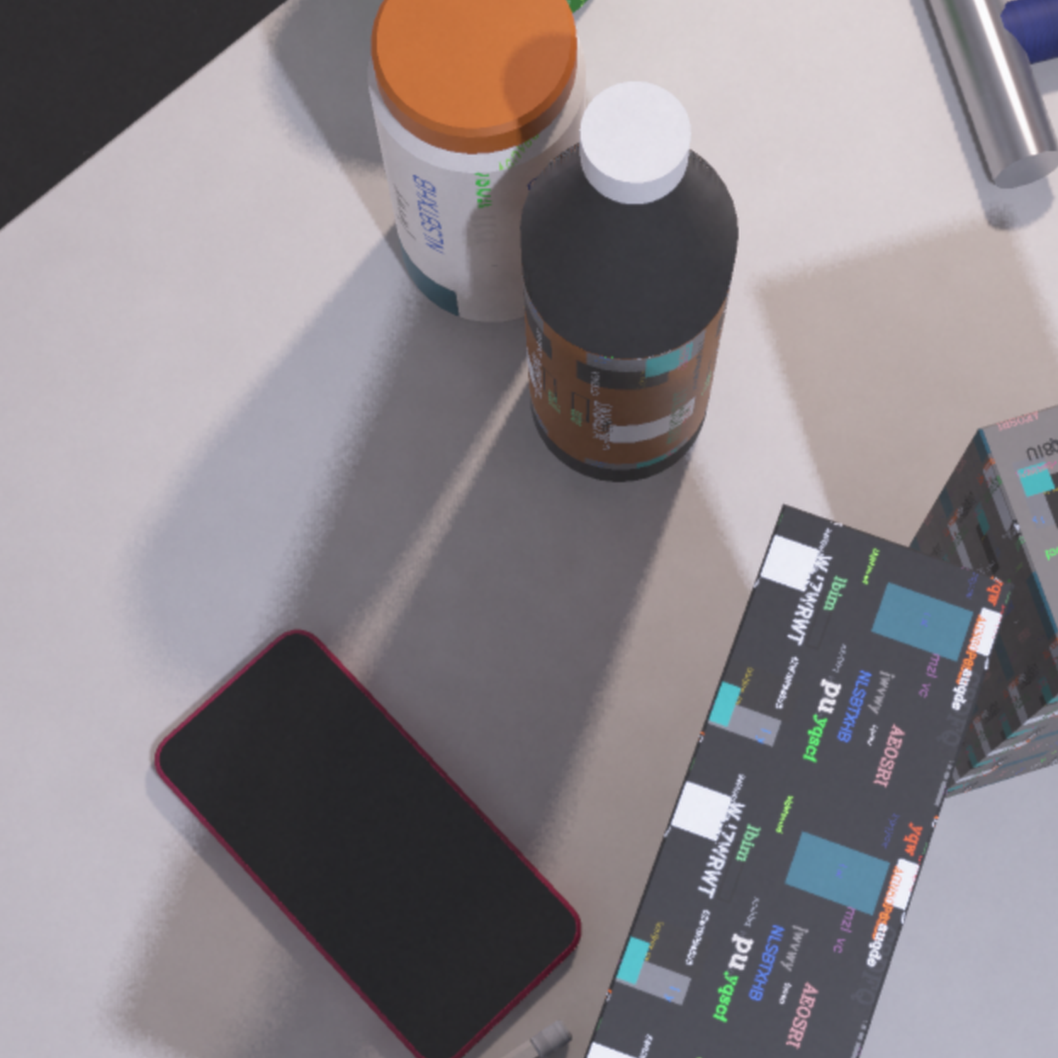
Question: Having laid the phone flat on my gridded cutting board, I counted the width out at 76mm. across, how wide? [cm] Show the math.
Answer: Actual span = 7.6 cm, as given
There's nothing to calculate: the width is 7.6 cm.
